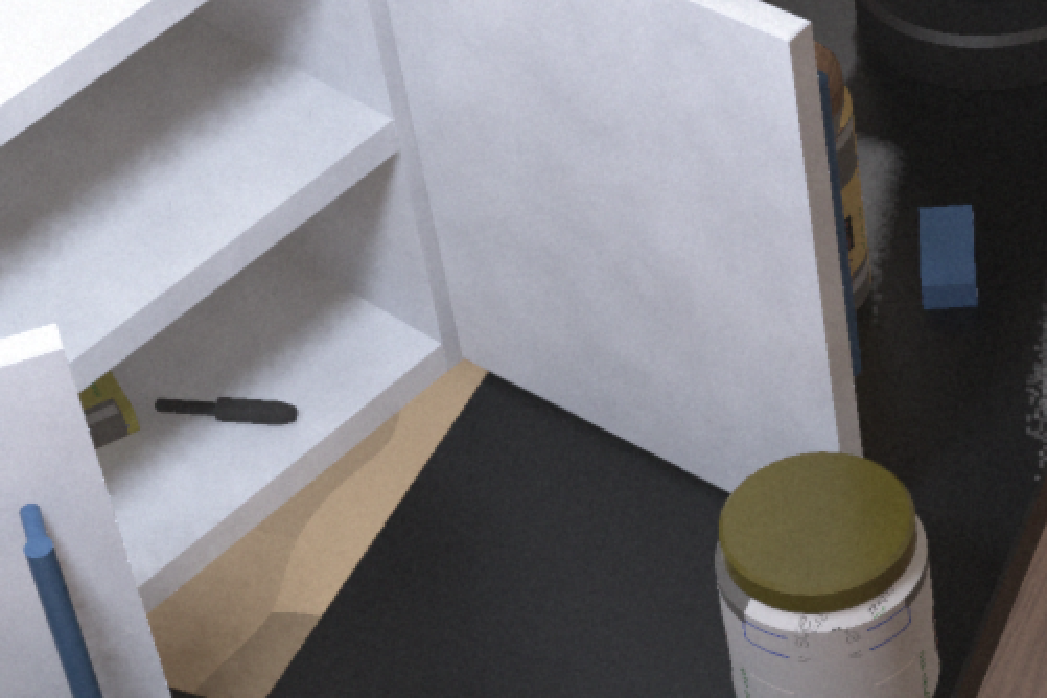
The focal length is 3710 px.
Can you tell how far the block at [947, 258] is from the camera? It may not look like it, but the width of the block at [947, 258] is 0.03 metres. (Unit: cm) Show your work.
Real size = 3.0 cm (your figure)
Edge pixels: (920, 258), (974, 255)
Size in the image = √((974 - 920)² + (258 - 255)²) = 54 px
Depth = focal length × real size / size in the image = 3710 × 3.0 / 54 = 206.1 cm
